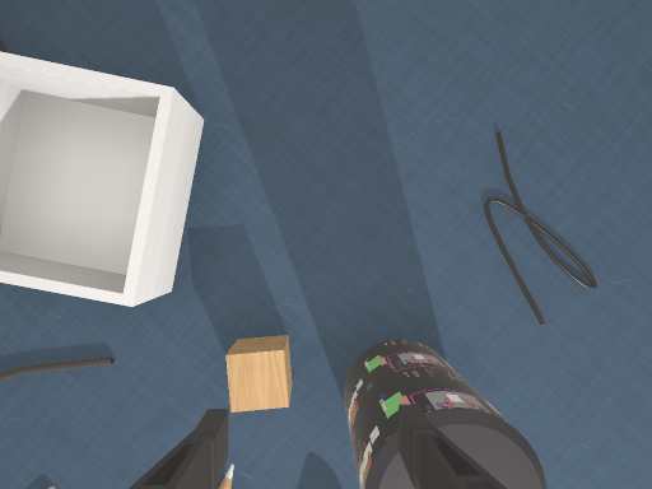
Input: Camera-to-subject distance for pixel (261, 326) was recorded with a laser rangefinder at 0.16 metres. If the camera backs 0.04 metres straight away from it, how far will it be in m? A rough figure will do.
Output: 0.2 metres
